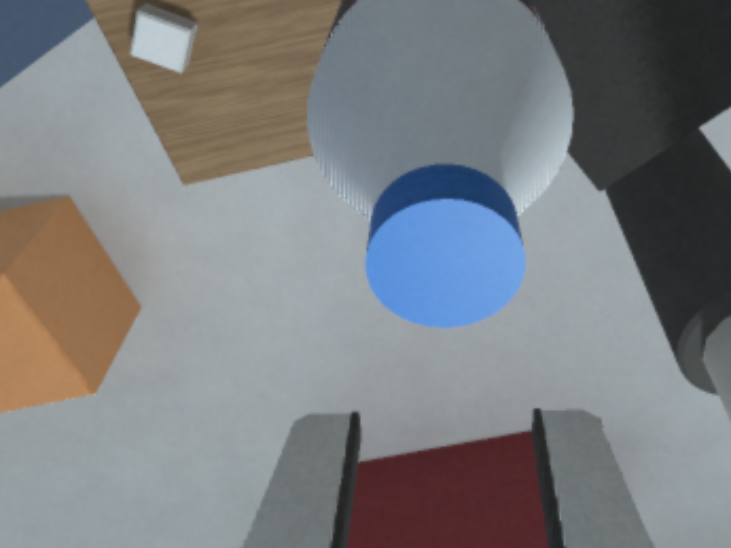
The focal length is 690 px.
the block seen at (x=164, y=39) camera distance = 29.9 centimeters
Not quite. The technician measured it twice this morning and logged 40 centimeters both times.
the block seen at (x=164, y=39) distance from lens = 40 centimeters
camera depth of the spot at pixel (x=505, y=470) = 198 centimeters
